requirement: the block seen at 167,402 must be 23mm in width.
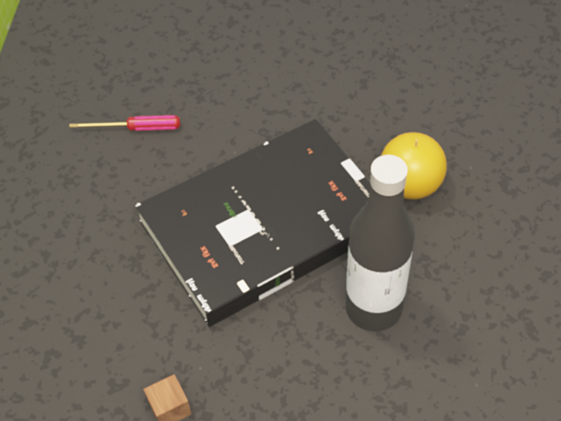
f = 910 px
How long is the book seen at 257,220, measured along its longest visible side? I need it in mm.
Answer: 233
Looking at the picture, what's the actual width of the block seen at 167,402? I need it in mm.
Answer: 32
